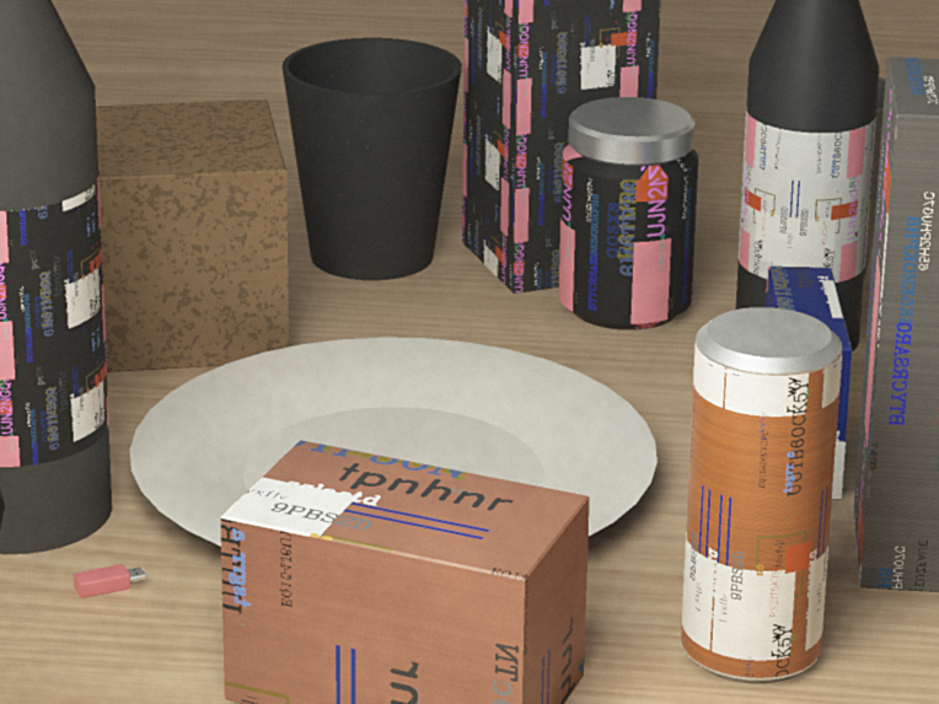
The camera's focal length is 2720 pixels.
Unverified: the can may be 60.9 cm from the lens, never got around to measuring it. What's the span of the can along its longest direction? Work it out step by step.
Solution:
Distance ≈ 100.7 cm
Endpoints: (752, 682), (770, 309)
Apparent size = √((770 - 752)² + (682 - 309)²) = 373 px
Real size = distance × apparent size / focal length = 100.7 × 373 / 2720 = 13.8 cm
